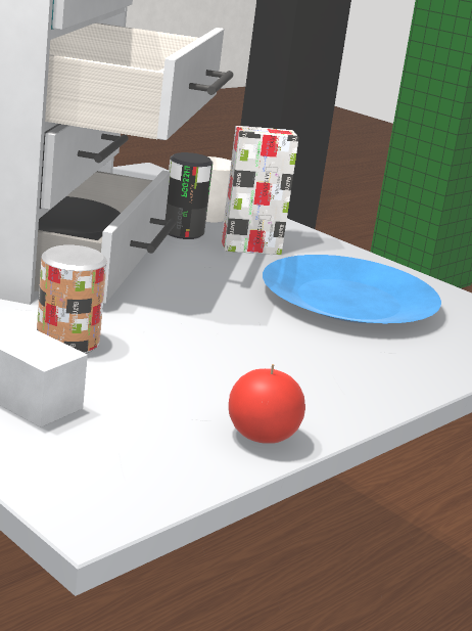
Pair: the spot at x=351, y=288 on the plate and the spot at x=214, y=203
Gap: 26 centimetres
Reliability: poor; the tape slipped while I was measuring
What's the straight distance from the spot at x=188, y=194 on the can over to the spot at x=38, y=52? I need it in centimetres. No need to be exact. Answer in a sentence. In the real scene, the spot at x=188, y=194 on the can and the spot at x=38, y=52 are separated by 44 centimetres, point to point.
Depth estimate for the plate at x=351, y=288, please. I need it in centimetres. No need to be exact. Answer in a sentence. Measured from the camera, the plate at x=351, y=288 is 151 centimetres away.
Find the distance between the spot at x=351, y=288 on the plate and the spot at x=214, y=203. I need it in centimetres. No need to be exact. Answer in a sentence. The 3D distance between the spot at x=351, y=288 on the plate and the spot at x=214, y=203 comes to 31 centimetres.
